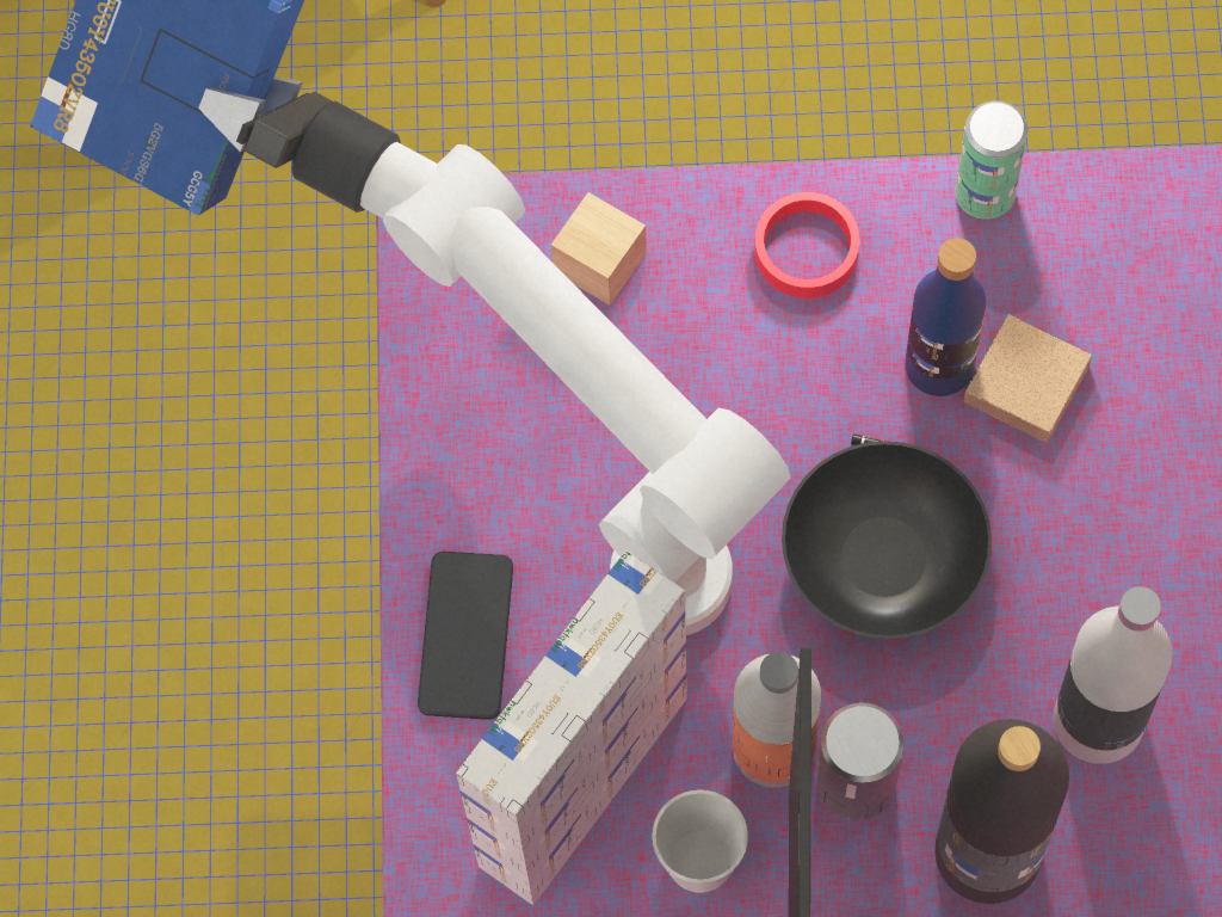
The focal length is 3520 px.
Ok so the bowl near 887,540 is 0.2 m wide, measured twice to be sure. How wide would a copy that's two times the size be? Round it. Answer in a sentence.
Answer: That would be 0.4 m.
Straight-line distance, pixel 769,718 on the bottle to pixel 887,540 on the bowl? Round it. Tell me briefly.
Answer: Straight line: 0.3 m.
